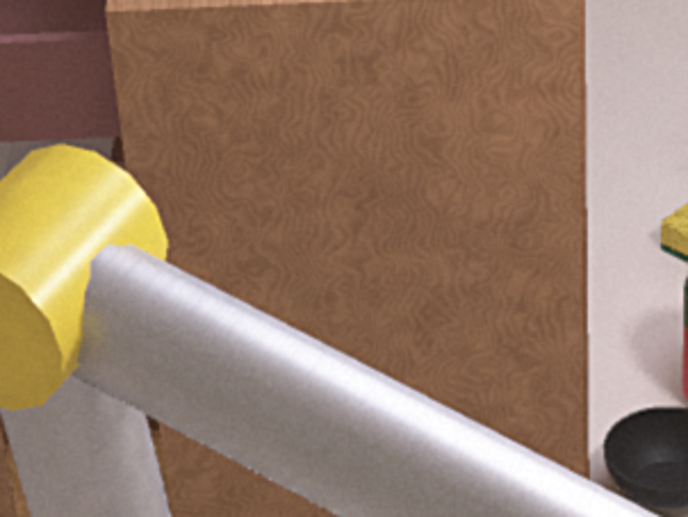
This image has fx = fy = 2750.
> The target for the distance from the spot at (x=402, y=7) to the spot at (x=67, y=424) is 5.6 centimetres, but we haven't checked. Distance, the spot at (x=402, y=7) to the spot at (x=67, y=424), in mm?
322 millimeters
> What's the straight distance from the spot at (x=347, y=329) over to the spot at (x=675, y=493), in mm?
326 millimeters
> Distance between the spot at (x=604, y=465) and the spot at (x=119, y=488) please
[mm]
652 millimeters
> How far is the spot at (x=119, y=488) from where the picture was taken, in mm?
1282 millimeters
